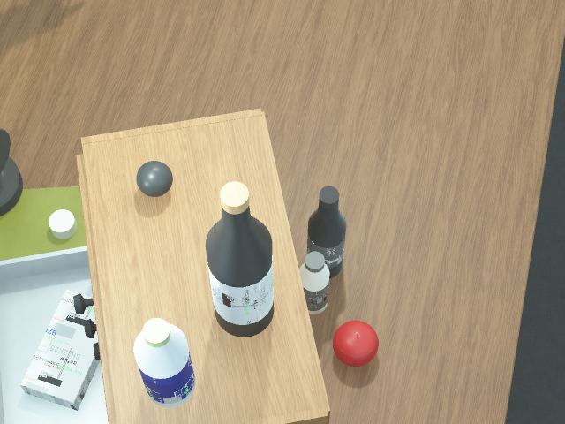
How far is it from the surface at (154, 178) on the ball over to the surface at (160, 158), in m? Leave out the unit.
0.07
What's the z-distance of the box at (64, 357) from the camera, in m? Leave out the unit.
1.7
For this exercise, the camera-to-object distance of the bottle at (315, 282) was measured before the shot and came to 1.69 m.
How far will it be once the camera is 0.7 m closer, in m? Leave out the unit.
0.99
